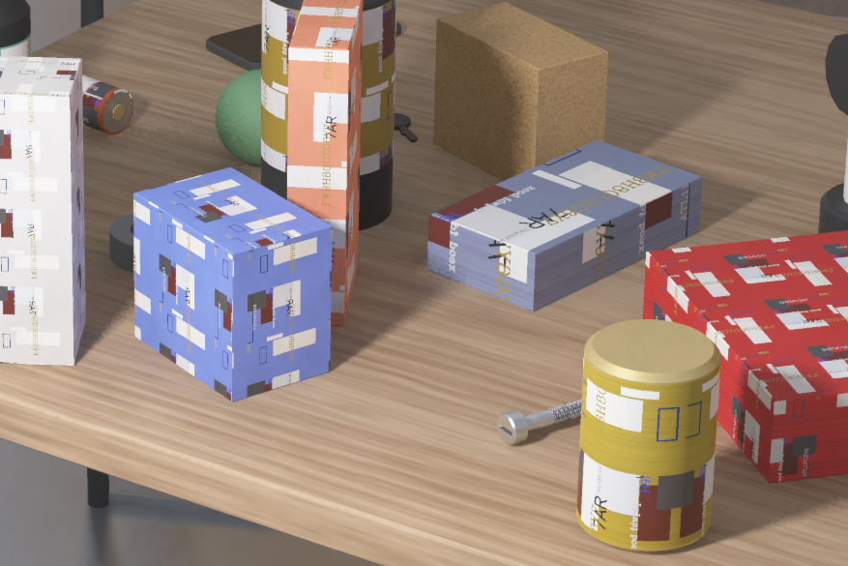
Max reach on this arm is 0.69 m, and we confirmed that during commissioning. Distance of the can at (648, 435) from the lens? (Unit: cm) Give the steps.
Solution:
True span ~ 12.8 cm
Opposite edges: (640, 553), (654, 319)
Apparent span = sqrt((654 - 640)**2 + (553 - 319)**2) = 234 px
Focal length ~ 3460 px
Depth = focal length * true span / apparent span = 3460 * 12.8 / 234 = 189.3 cm
